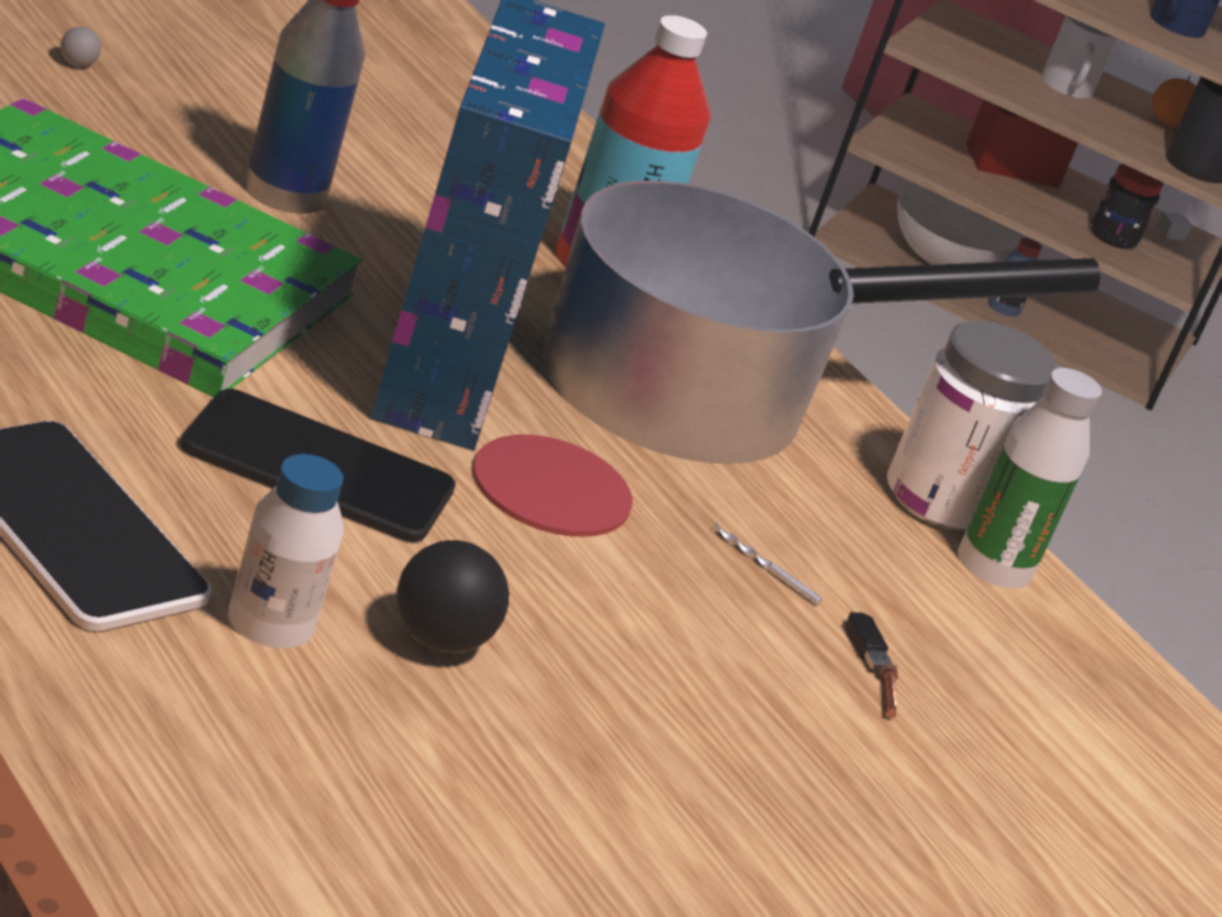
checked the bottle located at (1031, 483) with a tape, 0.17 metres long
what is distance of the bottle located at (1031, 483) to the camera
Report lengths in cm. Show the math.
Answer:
Physical size: about 17.0 cm (your figure)
Edge pixels: (987, 581), (1081, 372)
Size in the image = sqrt((1081 - 987)^2 + (581 - 372)^2) = 229 px
Focal length: about 2640 px
Distance from the camera = focal length * physical size / size in the image = 2640 * 17.0 / 229 = 196.0 cm
